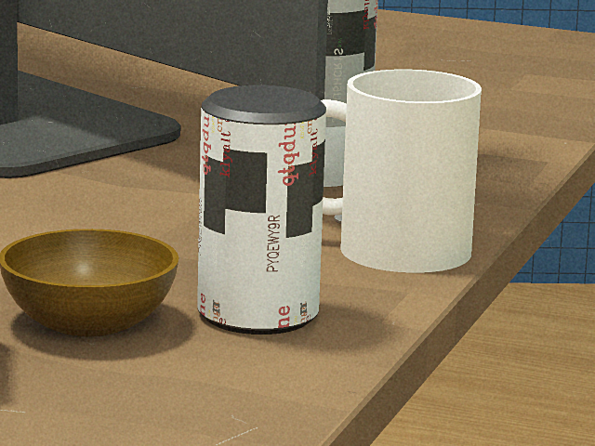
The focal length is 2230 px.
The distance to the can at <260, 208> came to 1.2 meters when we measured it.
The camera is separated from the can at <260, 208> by 1.2 meters.
